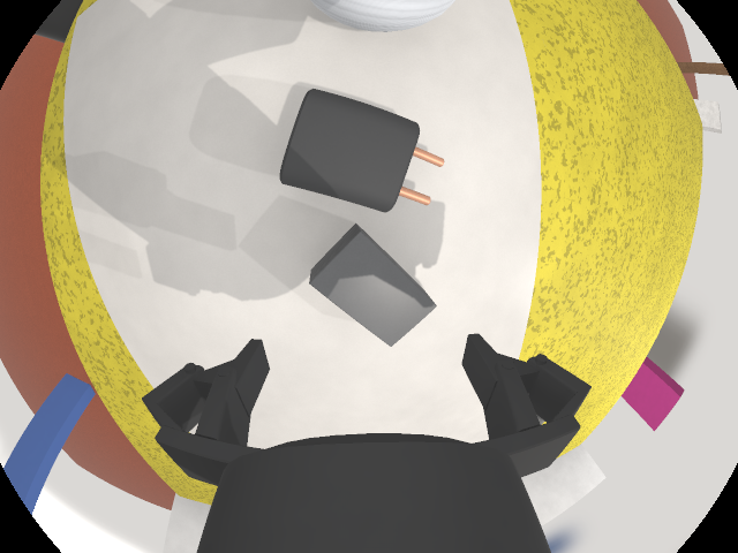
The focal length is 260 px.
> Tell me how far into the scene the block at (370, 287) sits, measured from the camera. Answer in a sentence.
It's 11.7 cm away.
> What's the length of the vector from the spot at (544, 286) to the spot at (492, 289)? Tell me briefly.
About 5.3 cm apart.
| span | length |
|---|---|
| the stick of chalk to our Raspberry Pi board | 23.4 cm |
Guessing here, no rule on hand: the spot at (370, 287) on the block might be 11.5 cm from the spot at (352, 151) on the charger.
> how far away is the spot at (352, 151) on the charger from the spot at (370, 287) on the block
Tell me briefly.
About 6 cm, straight-line.
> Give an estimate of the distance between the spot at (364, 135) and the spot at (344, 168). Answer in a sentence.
I get 1.5 cm.
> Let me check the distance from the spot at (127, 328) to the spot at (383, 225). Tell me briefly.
Around 18.8 cm, point to point.
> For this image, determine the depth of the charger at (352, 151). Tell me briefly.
8.7 cm or so.
